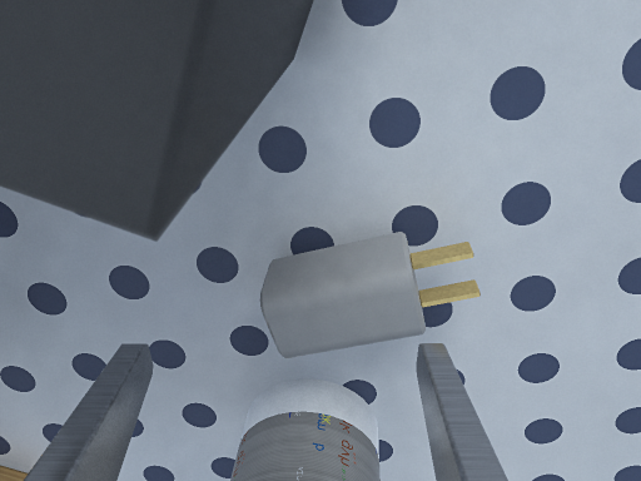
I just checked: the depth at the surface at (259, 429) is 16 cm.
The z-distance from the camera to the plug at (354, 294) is 12.4 cm.
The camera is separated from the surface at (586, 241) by 14 cm.
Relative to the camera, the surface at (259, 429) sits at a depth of 16 cm.
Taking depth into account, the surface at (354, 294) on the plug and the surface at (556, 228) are 6.2 cm apart.
